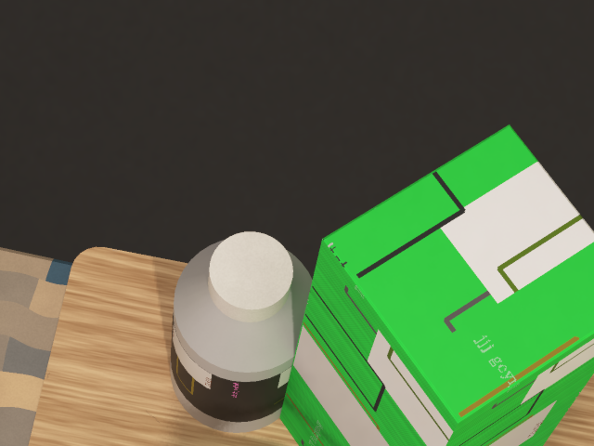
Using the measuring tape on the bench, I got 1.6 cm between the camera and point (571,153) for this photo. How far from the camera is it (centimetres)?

About 157.2 cm, going by the photo. Is 1.6 cm a typo?

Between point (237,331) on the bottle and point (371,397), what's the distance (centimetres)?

6.8 cm.

